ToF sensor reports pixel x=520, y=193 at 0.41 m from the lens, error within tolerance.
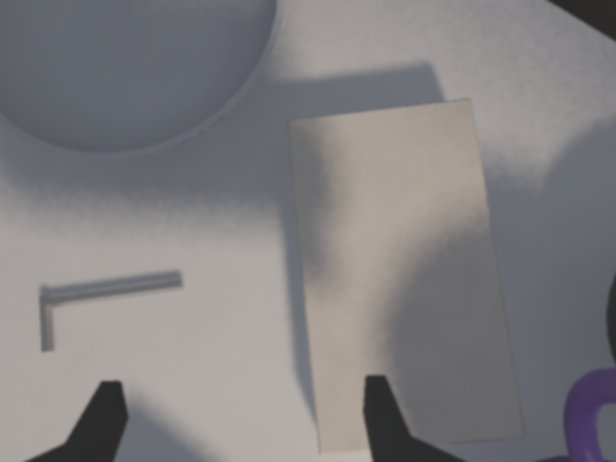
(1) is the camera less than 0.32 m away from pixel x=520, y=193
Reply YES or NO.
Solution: NO.
